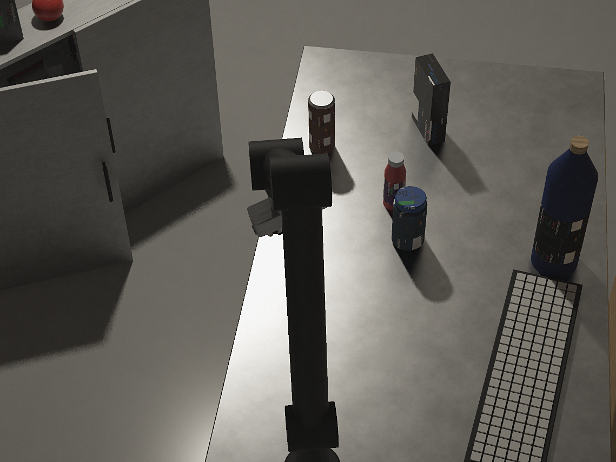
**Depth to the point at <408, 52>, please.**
Depth: 4.12m.

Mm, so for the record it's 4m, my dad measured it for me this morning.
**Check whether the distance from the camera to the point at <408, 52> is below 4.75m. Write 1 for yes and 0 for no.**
1

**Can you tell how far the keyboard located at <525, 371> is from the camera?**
2.02m.

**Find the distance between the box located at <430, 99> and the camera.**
That's 2.32m.

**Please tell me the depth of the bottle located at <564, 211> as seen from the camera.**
2.04m from the camera.

